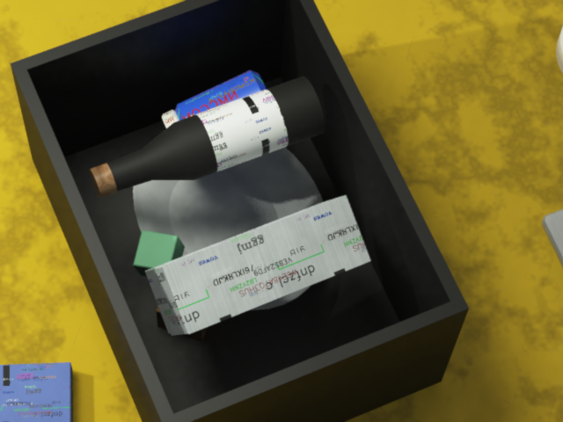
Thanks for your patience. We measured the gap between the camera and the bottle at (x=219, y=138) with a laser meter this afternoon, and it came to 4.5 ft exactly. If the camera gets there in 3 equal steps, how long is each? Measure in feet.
1.5 ft
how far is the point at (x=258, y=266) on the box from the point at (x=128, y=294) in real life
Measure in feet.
0.6 ft
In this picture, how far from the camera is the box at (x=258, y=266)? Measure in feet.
4.4 ft
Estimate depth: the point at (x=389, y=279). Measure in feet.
4.8 ft
